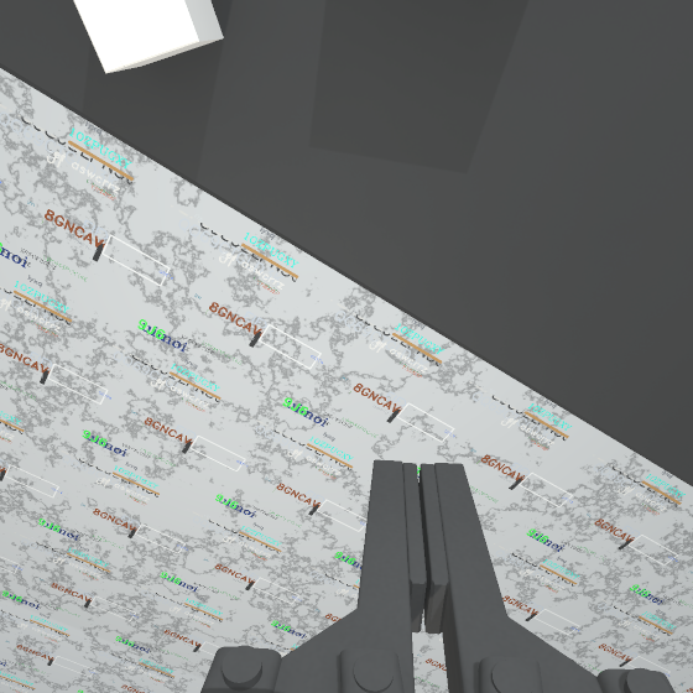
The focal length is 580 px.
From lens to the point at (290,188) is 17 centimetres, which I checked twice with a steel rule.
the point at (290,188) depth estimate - 17 centimetres.
